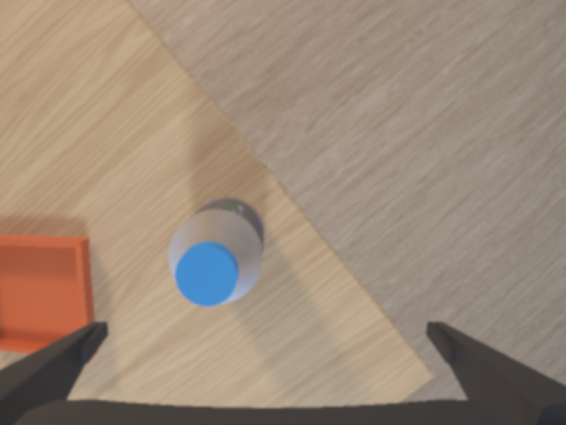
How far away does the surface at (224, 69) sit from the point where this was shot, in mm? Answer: It's 1124mm away.
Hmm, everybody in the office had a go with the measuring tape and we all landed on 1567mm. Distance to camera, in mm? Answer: That's given as 1567mm.
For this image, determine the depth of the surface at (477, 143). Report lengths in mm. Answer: Depth: 1618mm.
